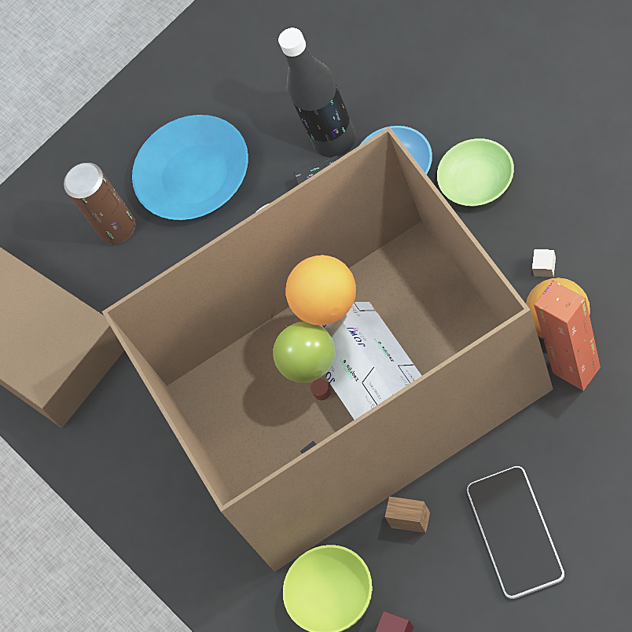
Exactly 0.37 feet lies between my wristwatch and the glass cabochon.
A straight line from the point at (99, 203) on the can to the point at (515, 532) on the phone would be 2.2 feet long.
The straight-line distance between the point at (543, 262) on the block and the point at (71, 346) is 2 feet.
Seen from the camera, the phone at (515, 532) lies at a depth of 6.2 feet.
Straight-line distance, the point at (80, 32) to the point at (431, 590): 6.4 feet.
